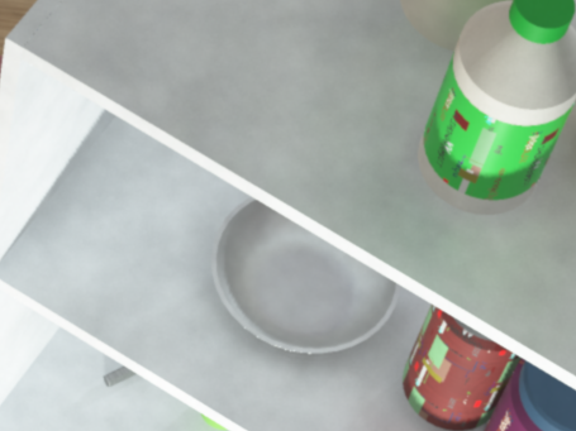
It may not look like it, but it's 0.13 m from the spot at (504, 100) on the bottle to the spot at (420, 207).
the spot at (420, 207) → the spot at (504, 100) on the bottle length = 0.13 m
